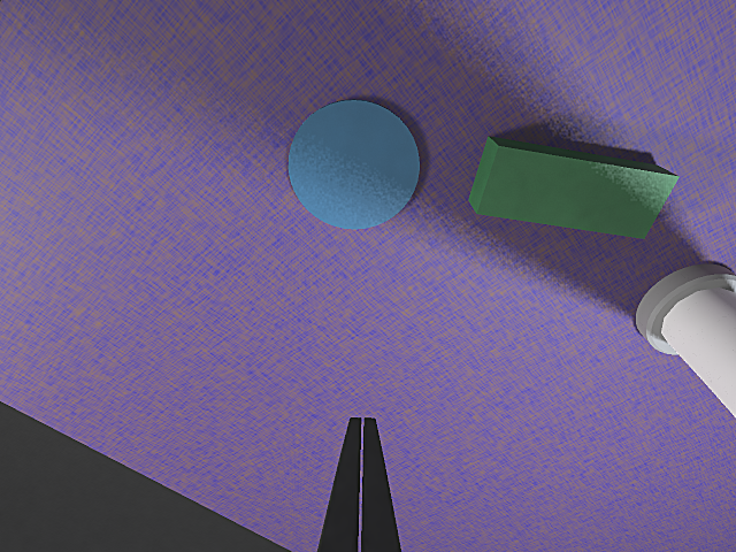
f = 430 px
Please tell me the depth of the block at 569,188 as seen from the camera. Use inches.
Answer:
12 inches
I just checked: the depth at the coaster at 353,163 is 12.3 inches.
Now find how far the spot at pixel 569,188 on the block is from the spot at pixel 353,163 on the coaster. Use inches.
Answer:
6.1 inches
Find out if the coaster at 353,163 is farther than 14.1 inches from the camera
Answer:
no
